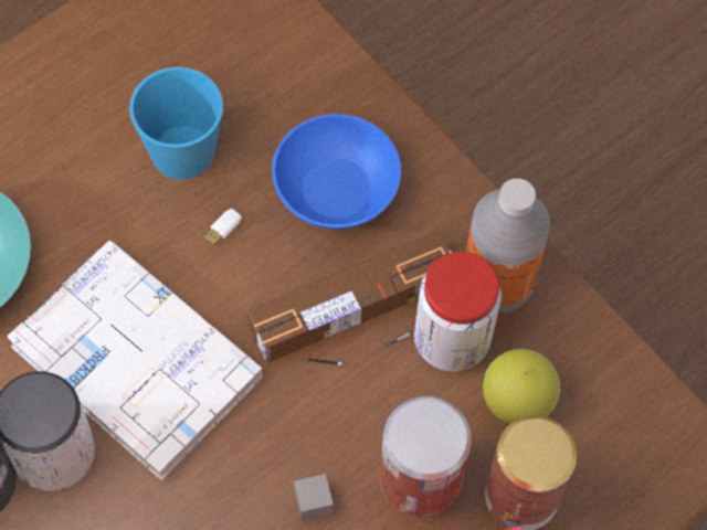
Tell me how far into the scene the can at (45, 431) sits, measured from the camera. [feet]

4.6ft

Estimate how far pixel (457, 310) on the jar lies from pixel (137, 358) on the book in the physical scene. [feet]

1ft

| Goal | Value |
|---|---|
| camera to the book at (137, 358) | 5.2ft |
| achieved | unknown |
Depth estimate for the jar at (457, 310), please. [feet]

4.8ft

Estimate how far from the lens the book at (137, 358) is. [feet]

5ft

